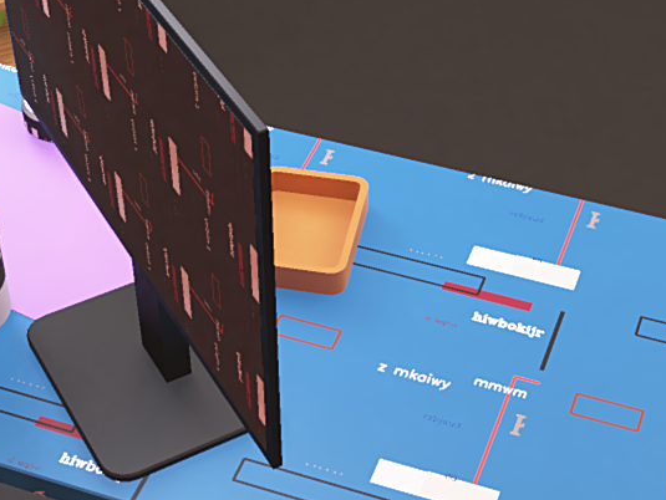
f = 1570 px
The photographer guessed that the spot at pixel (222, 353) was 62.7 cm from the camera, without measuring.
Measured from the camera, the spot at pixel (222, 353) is 119.5 cm away.
